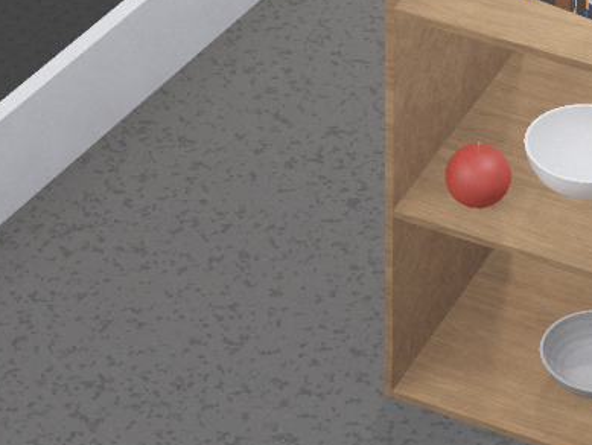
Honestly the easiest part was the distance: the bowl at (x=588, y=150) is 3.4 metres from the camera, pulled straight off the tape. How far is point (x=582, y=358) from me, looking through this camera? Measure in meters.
3.55
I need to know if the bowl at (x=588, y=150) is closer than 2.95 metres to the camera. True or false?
False.
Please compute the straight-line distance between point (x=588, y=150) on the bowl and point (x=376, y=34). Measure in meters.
0.77
